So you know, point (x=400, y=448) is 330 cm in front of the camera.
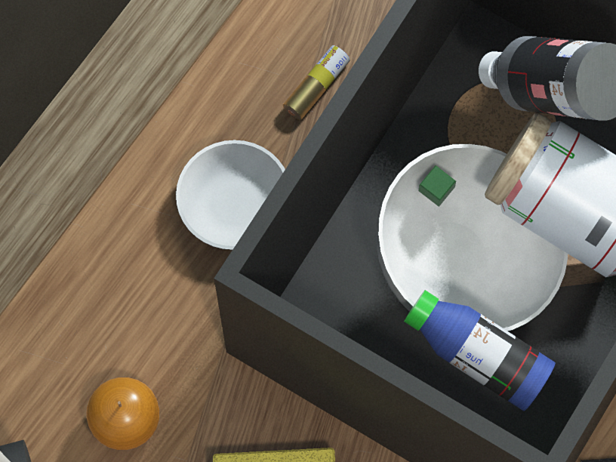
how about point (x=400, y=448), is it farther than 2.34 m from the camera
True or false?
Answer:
True
